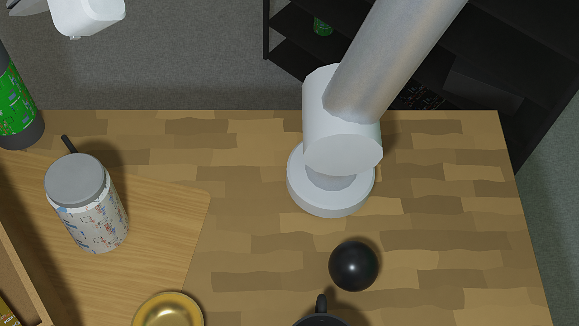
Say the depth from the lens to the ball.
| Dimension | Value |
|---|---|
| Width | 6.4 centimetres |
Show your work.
Actual size ≈ 6.4 cm, as given
Edge pixels: (328, 266), (378, 266)
Apparent size = 378 - 328 = 50 px
Focal length ≈ 590 px
Distance from the camera = focal length * actual size / apparent size = 590 * 6.4 / 50 = 75.5 cm
